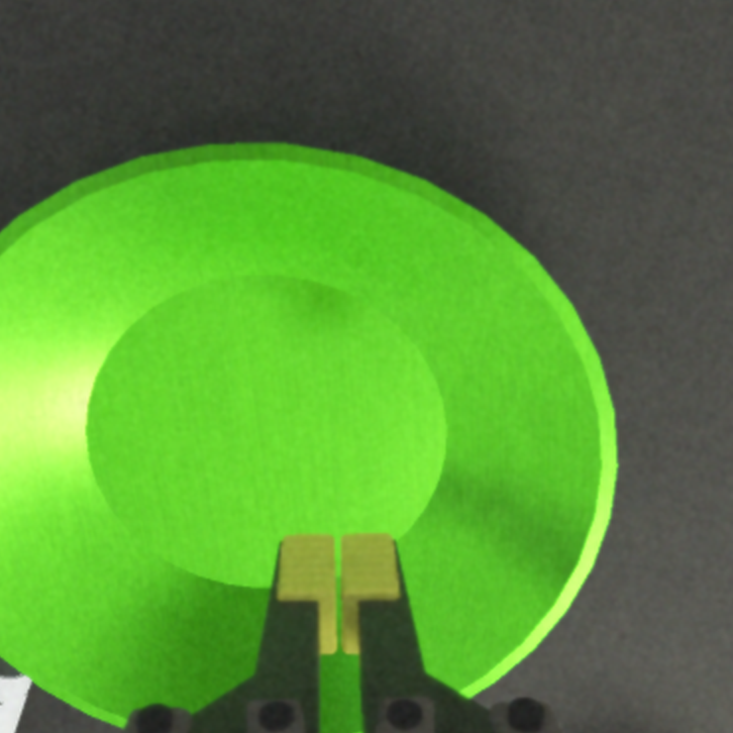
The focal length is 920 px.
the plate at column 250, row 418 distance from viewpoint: 208mm
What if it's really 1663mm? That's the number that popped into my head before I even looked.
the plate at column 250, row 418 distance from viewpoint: 208mm
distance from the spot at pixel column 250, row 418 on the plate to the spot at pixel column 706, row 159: 112mm
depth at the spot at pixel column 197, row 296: 195mm
